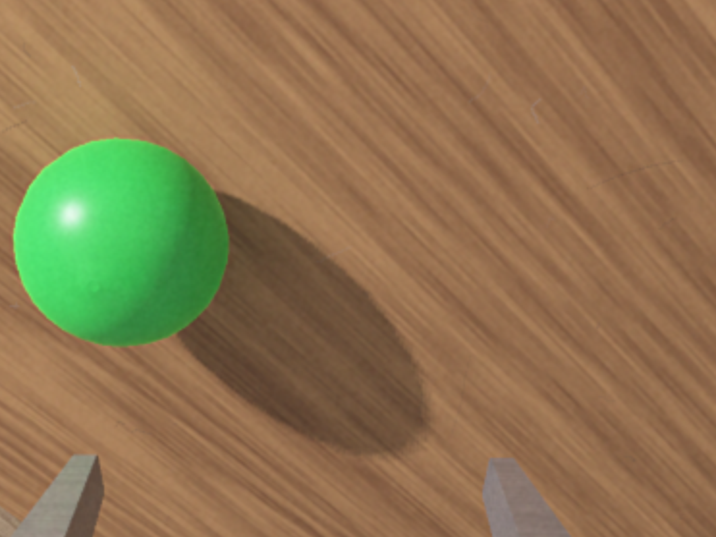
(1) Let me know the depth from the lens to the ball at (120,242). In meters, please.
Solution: approx. 0.163 meters
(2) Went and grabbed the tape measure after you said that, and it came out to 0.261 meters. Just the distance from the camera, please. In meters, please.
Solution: 0.261 meters
